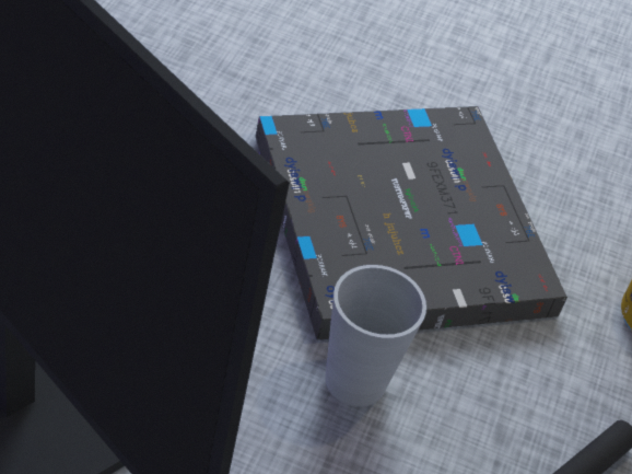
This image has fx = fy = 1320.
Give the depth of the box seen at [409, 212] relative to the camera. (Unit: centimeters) 119.4 cm
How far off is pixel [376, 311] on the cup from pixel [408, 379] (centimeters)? 7.3 cm
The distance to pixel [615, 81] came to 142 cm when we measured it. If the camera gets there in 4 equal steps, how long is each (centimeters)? 35.5 cm
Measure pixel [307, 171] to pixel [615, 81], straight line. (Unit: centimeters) 40.5 cm
